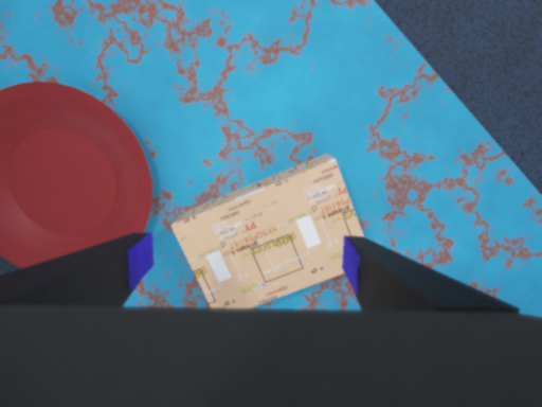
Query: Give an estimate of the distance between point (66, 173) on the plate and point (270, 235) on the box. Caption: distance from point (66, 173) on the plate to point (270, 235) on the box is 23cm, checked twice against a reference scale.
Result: I get 23cm.
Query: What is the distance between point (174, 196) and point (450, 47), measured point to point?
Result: 32.1cm
